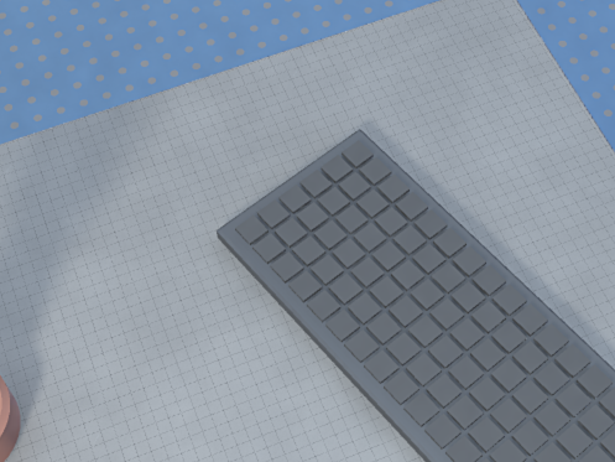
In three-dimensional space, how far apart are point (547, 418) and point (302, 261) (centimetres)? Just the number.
19

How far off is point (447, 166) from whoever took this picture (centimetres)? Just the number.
84.8

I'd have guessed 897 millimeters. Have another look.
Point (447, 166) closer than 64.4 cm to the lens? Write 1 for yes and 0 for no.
0

